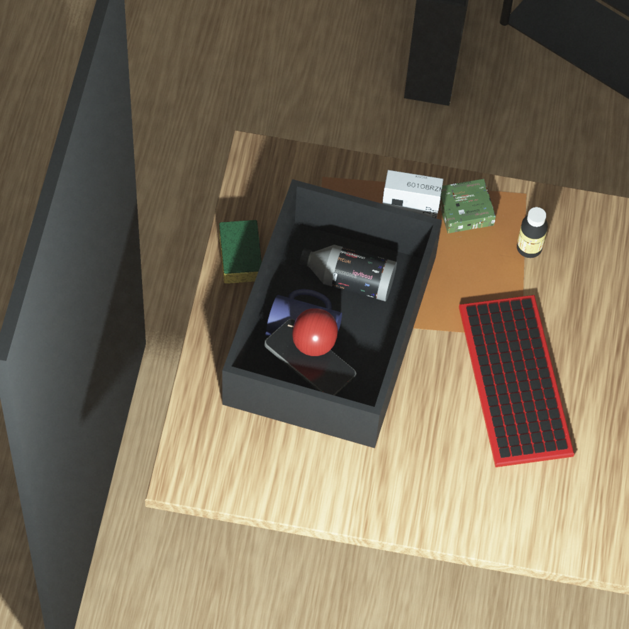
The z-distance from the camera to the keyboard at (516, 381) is 357 cm.
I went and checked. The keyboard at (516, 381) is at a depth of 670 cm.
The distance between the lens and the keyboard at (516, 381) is 670 cm.
